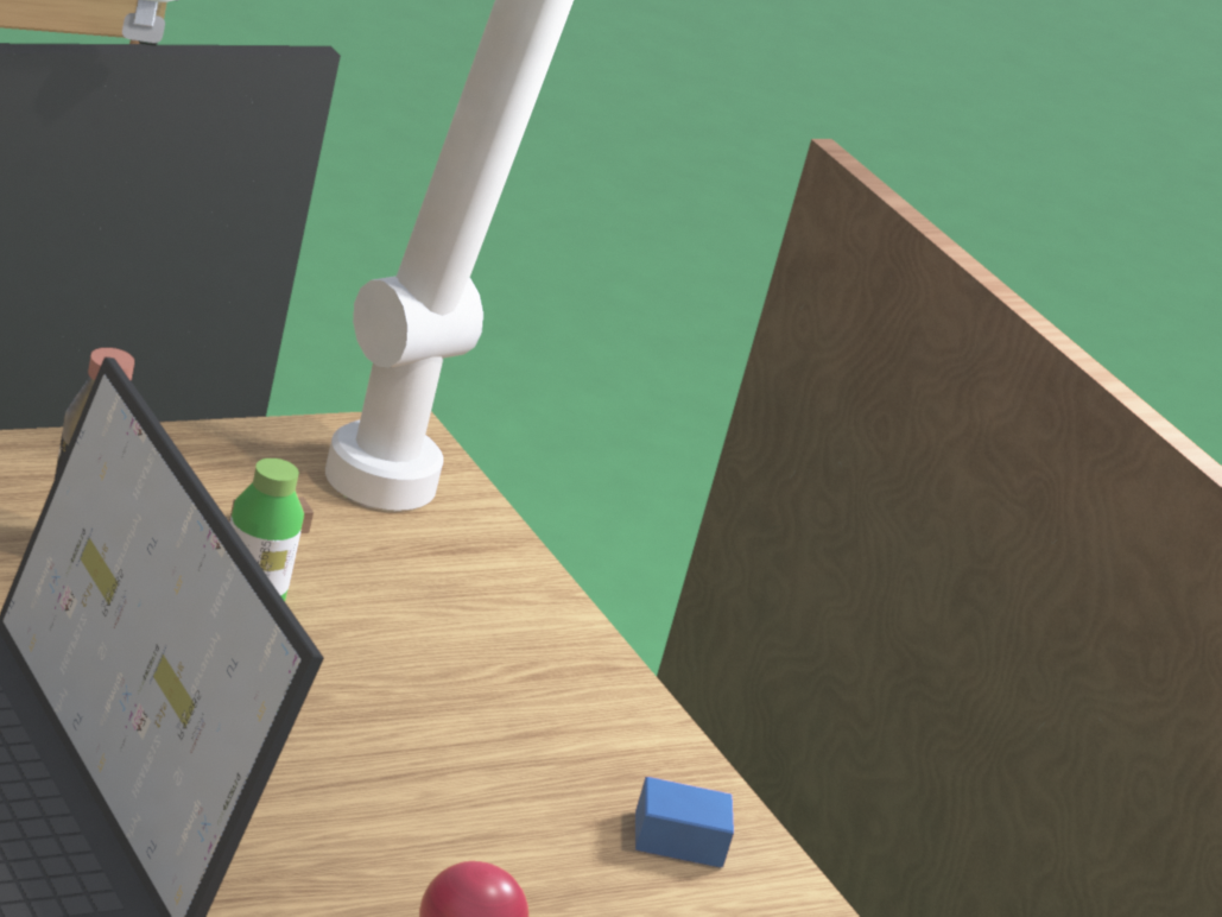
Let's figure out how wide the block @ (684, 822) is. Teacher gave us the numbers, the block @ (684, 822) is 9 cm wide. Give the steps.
Real span = 9.0 cm (your figure)
So the width is 9.0 cm.
